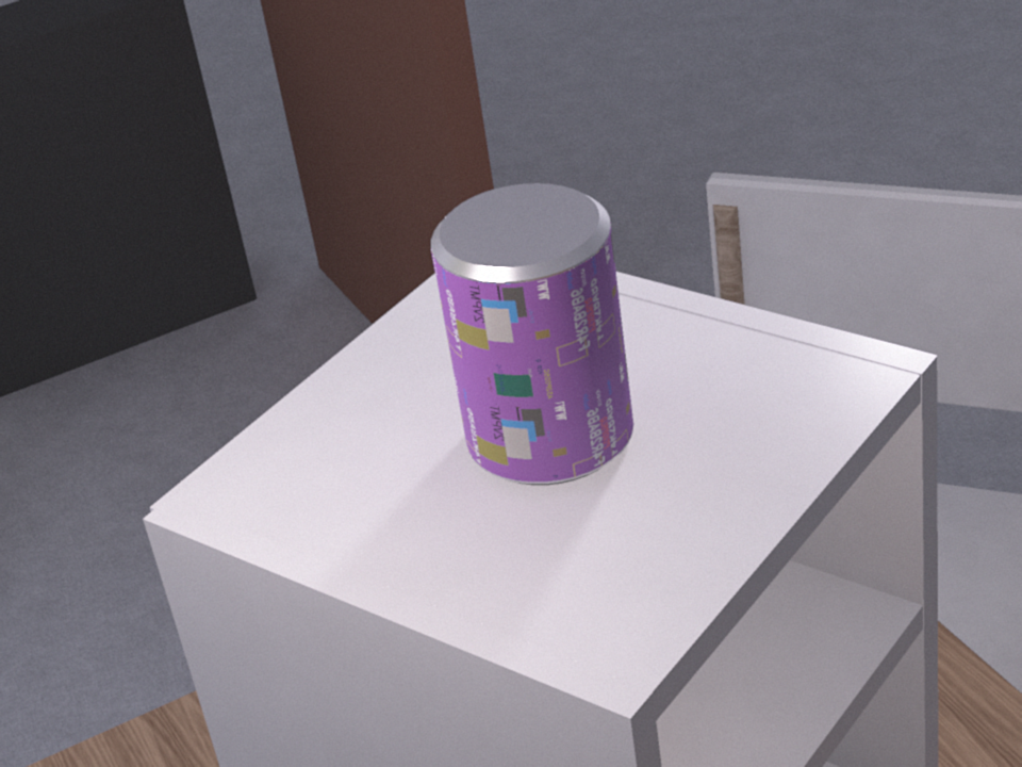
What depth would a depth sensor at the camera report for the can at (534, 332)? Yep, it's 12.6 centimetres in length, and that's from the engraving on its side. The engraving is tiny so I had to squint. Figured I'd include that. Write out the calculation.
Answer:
Real size ≈ 12.6 cm (your figure)
Endpoints: (515, 186), (550, 484)
Size in the image = √((550 - 515)² + (484 - 186)²) = 300 px
Focal length ≈ 1920 px
Distance from the camera = focal length · real size / size in the image = 1920 · 12.6 / 300 = 80.6 cm
